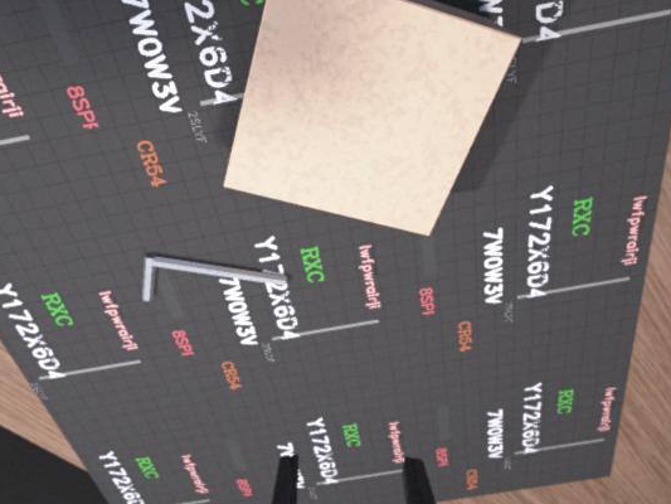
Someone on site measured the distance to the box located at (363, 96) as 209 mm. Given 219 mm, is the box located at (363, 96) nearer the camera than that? Yes
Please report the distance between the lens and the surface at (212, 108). Roughly 245 mm
